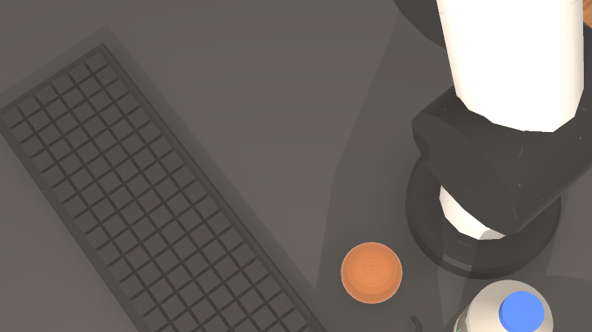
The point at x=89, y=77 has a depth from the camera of 759 mm.
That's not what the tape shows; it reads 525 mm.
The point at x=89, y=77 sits 525 mm from the camera.
